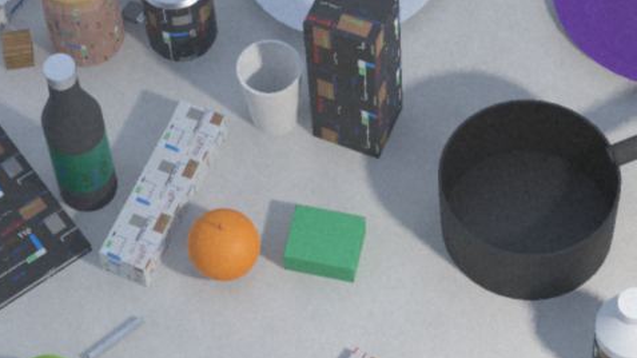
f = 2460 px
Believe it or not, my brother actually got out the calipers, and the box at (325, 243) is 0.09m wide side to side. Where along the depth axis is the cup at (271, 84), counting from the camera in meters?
3.19m.

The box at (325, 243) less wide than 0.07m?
No.

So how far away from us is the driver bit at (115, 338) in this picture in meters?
3.04m.

